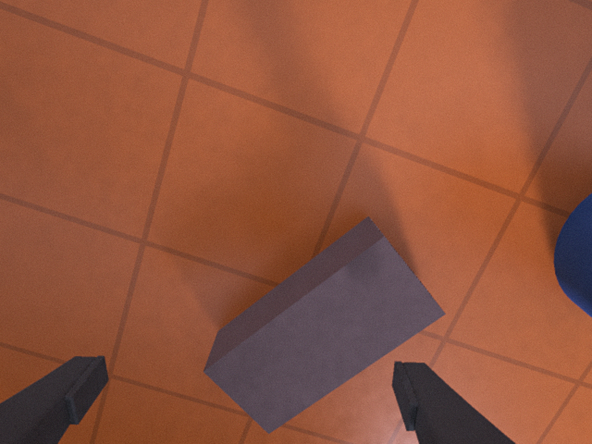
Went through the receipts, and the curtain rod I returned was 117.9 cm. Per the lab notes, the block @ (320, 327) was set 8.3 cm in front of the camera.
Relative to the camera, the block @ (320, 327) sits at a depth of 8.3 cm.
